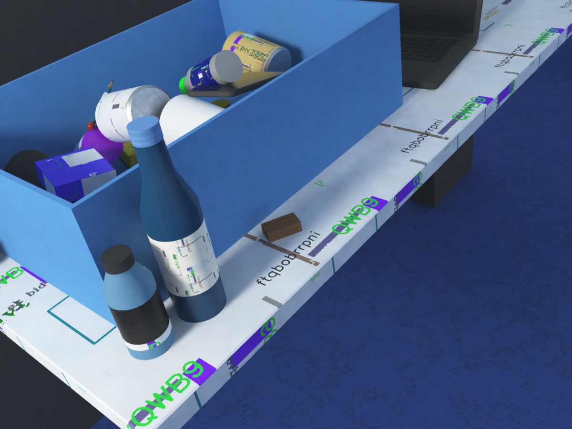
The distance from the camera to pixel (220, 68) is 0.791 meters.
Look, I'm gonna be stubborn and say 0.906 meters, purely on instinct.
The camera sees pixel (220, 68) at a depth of 0.791 meters.
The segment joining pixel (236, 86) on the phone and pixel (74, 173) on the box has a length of 0.241 meters.
